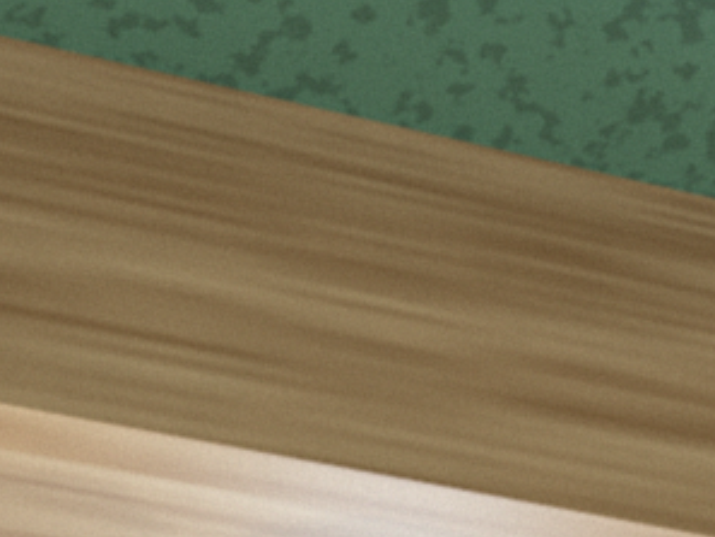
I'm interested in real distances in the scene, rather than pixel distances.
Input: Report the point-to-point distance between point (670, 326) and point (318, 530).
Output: ~0.048m
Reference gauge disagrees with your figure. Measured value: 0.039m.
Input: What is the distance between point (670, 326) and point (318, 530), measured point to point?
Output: 0.039m
